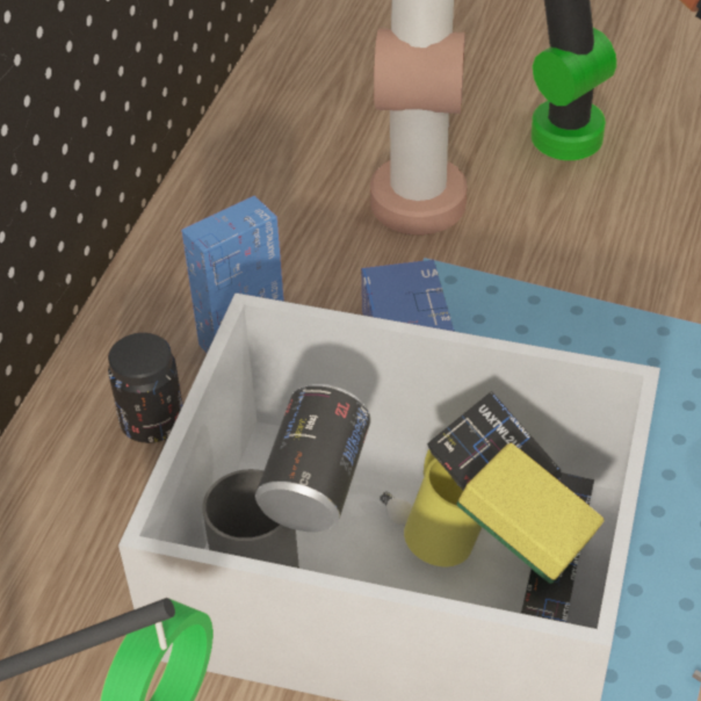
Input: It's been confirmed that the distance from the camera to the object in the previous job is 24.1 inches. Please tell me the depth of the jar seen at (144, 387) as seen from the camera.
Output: 55.8 inches
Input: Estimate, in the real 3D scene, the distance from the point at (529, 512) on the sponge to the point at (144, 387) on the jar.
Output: 16.4 inches
